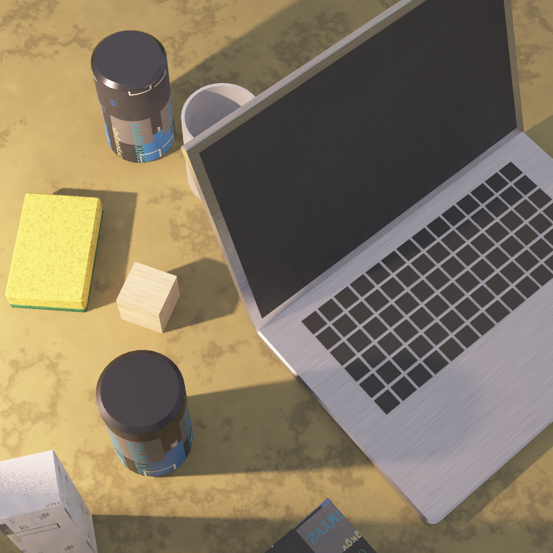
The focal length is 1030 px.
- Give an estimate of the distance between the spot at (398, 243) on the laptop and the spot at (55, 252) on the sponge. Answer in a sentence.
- The Euclidean distance from the spot at (398, 243) on the laptop to the spot at (55, 252) on the sponge measures 12.2 inches.
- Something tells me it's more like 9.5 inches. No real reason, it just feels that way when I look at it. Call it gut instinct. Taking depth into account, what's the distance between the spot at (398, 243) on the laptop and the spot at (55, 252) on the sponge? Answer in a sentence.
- The spot at (398, 243) on the laptop and the spot at (55, 252) on the sponge are 12.2 inches apart.
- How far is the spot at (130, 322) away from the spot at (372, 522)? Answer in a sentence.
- The 3D distance between the spot at (130, 322) and the spot at (372, 522) comes to 10.7 inches.
